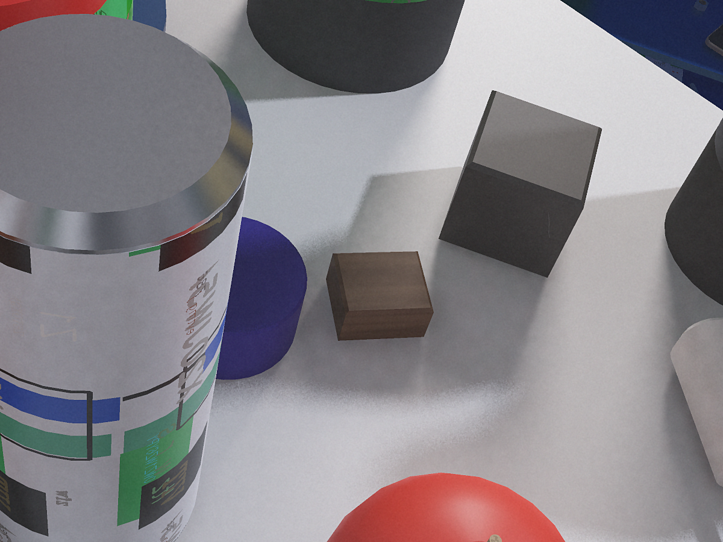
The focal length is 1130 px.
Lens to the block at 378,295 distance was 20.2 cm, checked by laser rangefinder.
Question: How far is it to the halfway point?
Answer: It works out to 10.1 cm.

